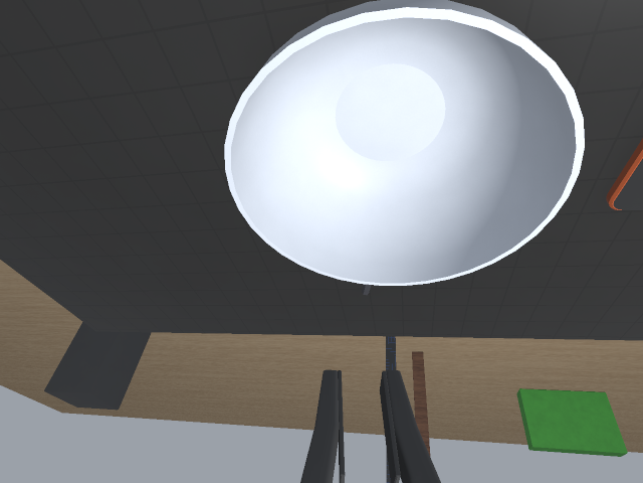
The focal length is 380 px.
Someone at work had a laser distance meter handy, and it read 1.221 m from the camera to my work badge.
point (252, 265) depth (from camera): 0.364 m
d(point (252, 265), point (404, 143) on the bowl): 0.193 m
